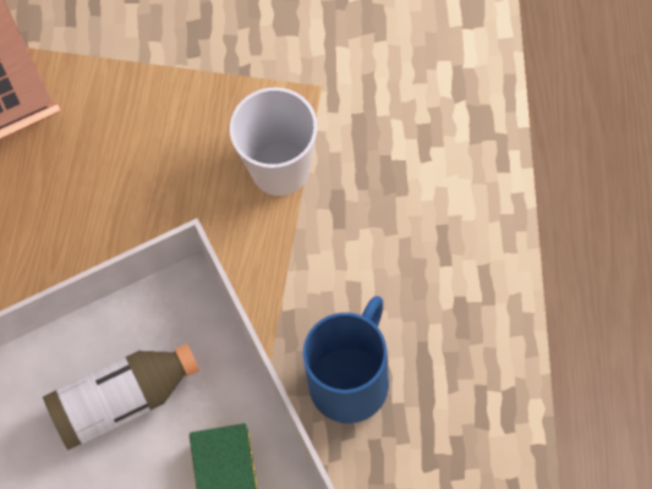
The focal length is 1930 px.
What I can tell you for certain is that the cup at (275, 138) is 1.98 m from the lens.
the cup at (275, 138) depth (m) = 1.98
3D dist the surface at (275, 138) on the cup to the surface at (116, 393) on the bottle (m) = 0.32
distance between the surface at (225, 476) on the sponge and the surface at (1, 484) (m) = 0.23
